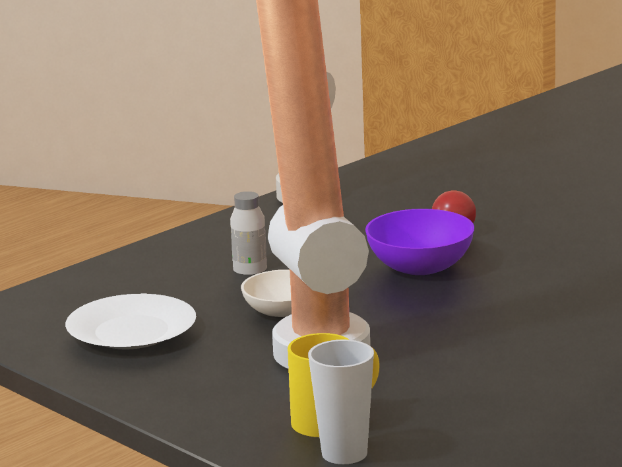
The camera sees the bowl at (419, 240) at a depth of 2.7 meters.
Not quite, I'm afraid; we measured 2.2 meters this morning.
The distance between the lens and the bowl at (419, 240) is 2.2 meters.
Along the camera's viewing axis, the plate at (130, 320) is 2.1 meters out.
